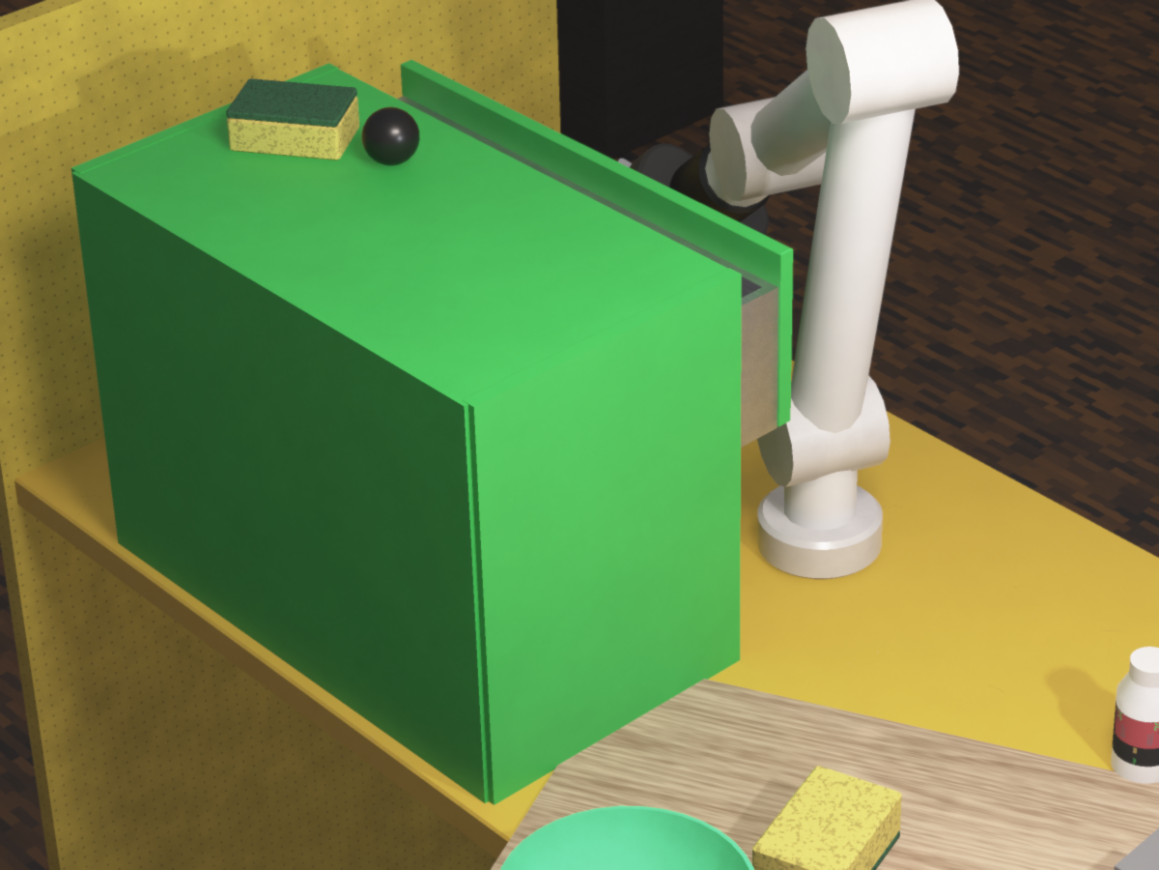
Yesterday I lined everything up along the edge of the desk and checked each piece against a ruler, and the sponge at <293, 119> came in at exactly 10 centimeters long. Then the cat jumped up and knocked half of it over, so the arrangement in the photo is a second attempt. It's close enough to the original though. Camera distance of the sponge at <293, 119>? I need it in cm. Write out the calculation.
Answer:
Actual span = 10.0 cm (given)
Edges: (226, 113), (359, 125)
Apparent span = sqrt((359 - 226)^2 + (125 - 113)^2) = 134 px
Focal length: about 3230 px
Depth = focal length * actual span / apparent span = 3230 * 10.0 / 134 = 241.0 cm
